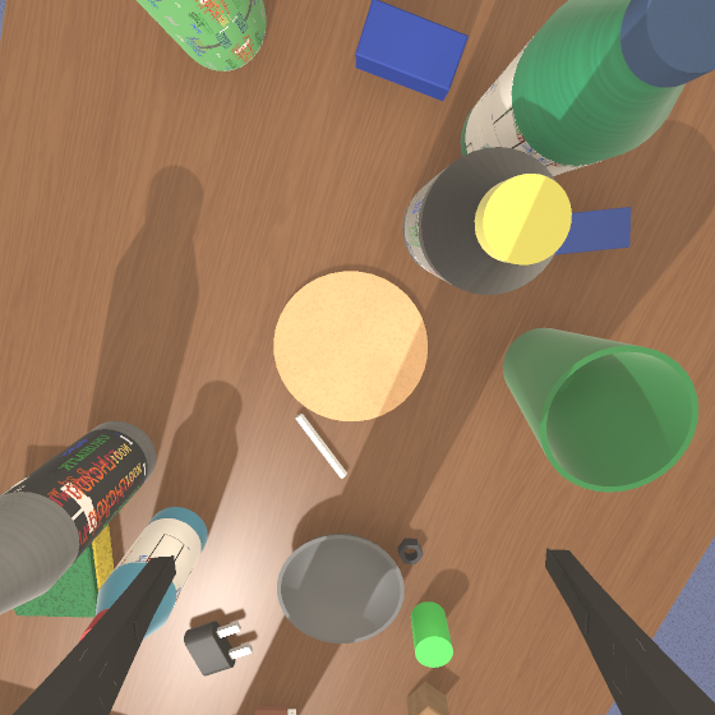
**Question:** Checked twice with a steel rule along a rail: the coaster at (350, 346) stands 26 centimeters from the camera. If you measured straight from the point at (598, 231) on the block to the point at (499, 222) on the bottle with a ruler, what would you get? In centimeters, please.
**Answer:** Straight line: 13 centimeters.

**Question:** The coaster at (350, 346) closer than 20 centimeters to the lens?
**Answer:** no

